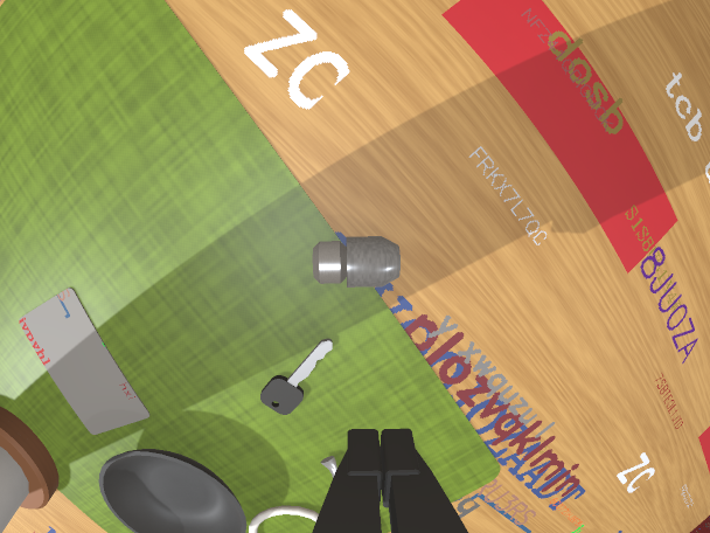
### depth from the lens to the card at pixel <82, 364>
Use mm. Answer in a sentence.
In camera coordinates, the card at pixel <82, 364> has a depth of 199 mm.

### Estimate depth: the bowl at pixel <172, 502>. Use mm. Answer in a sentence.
The z-distance from the camera to the bowl at pixel <172, 502> is 226 mm.

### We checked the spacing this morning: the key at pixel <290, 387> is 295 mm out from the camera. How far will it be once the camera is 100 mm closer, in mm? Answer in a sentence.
That comes to 195 mm.

